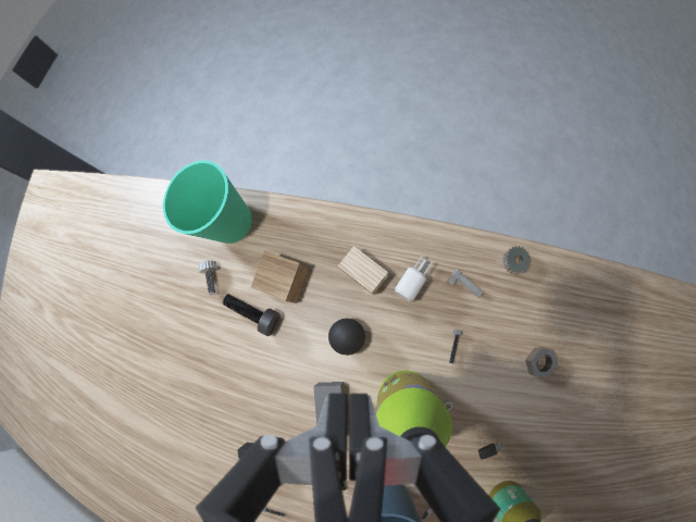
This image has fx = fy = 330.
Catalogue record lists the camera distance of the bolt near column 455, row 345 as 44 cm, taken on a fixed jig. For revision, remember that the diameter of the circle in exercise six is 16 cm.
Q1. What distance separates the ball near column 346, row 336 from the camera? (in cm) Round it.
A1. 42 cm.

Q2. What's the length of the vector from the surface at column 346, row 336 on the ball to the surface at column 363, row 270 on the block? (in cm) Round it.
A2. 9 cm.

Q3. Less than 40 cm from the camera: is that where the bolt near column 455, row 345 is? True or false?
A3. False.

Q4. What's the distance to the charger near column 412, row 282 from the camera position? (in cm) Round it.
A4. 43 cm.

